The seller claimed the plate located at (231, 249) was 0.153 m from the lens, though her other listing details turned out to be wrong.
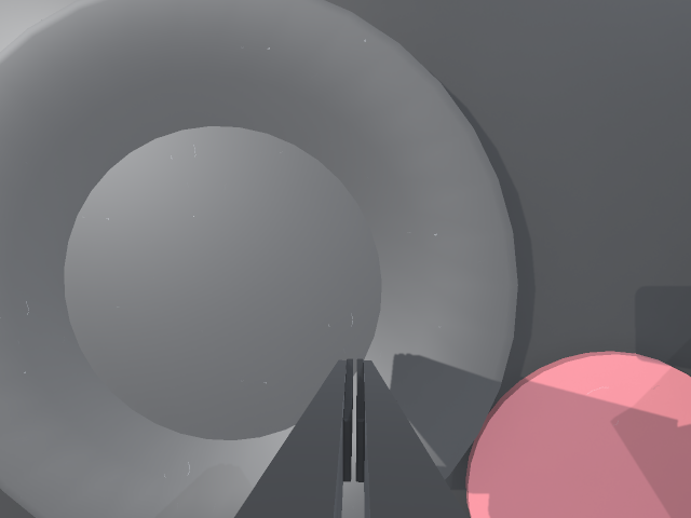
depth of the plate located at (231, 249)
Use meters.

around 0.184 m

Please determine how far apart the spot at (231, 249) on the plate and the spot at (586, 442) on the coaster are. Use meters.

around 0.148 m

